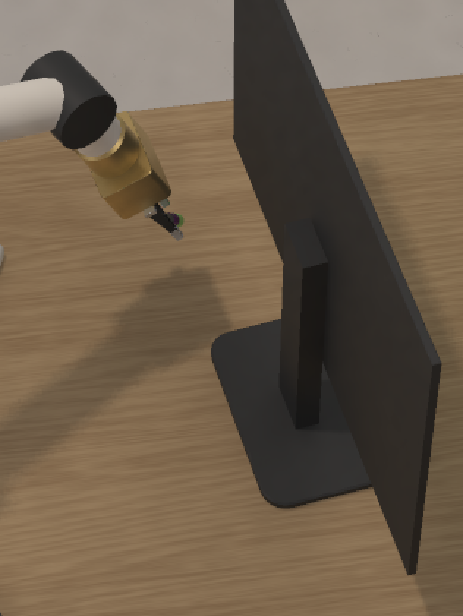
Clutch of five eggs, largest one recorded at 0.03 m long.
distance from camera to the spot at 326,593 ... 2.48 m
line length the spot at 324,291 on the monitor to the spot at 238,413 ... 0.24 m
